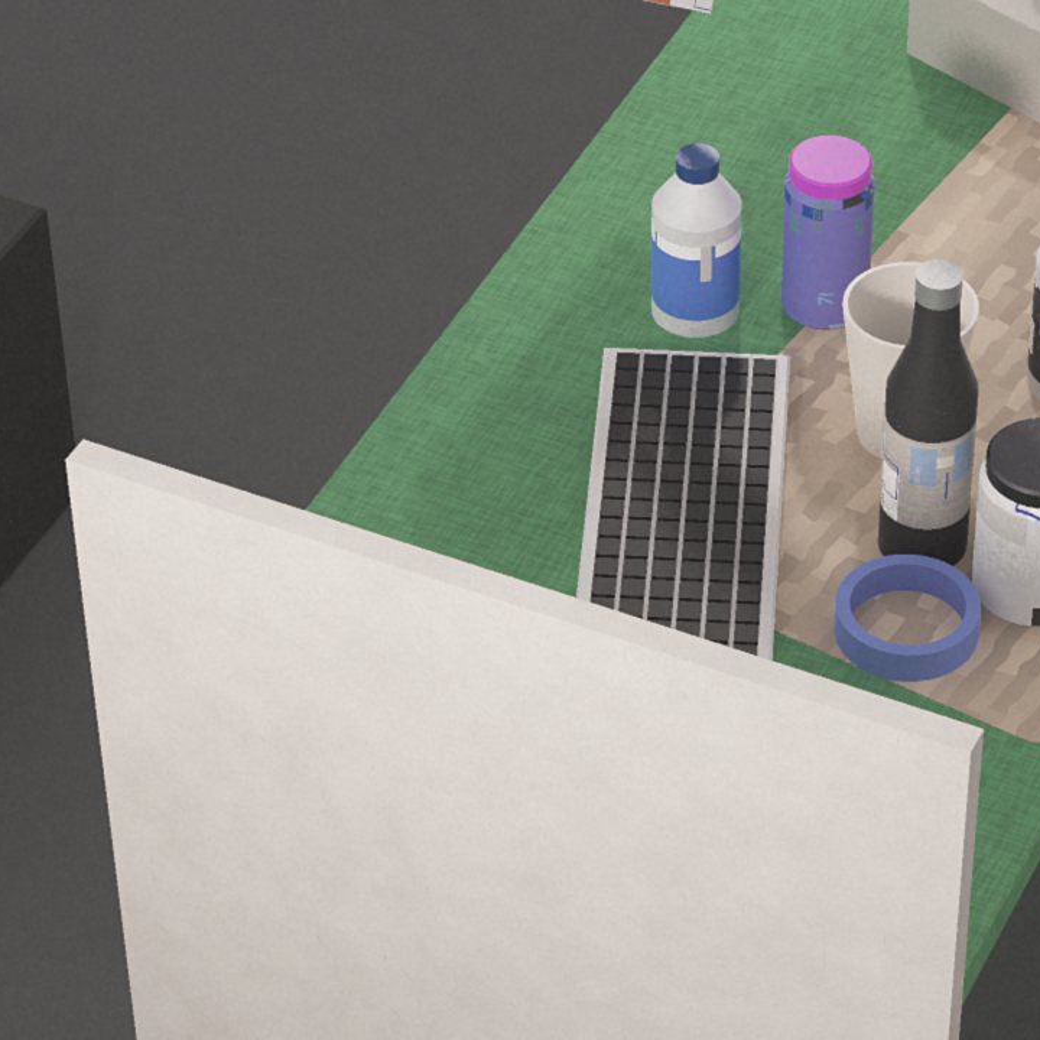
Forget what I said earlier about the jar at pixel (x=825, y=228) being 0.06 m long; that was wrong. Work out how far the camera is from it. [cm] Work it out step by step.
True size ≈ 13.9 cm
Opposite edges: (825, 328), (831, 136)
Apparent size = √((831 - 825)² + (328 - 136)²) = 192 px
Focal length ≈ 4200 px
Depth = focal length × true size / apparent size = 4200 × 13.9 / 192 = 304.1 cm
